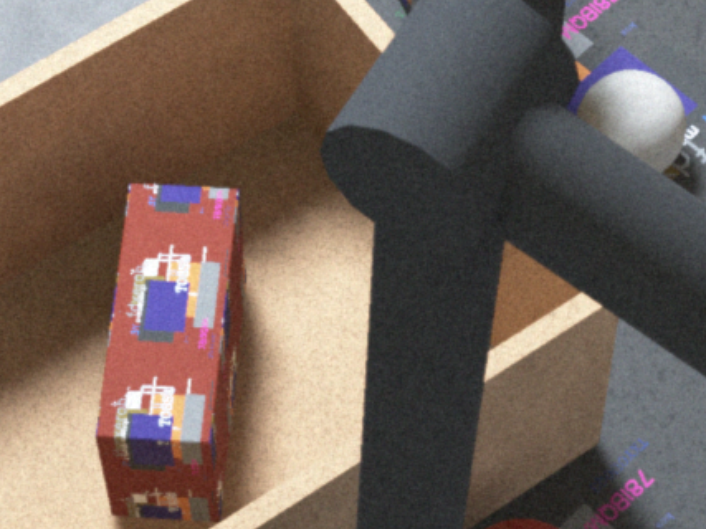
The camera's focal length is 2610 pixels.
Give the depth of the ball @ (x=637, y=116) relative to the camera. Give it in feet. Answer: Estimated at 5 feet.
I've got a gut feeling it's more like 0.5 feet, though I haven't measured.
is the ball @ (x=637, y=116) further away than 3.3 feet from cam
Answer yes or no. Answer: yes
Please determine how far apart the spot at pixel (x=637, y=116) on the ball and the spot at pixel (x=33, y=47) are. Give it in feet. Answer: ~4.1 feet
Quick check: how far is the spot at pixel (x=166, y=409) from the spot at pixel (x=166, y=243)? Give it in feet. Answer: Just about 0.3 feet.
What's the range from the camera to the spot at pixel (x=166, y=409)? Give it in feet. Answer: It's roughly 4.6 feet from the lens.
